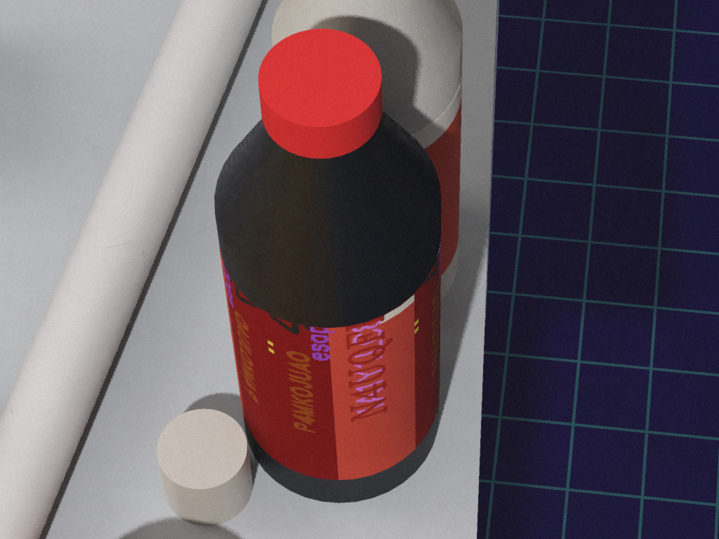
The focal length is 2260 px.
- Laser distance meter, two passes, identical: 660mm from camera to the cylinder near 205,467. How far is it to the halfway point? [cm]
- 33 centimetres
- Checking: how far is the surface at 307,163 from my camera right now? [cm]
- approx. 56.1 centimetres
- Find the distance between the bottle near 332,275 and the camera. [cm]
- approx. 57.7 centimetres
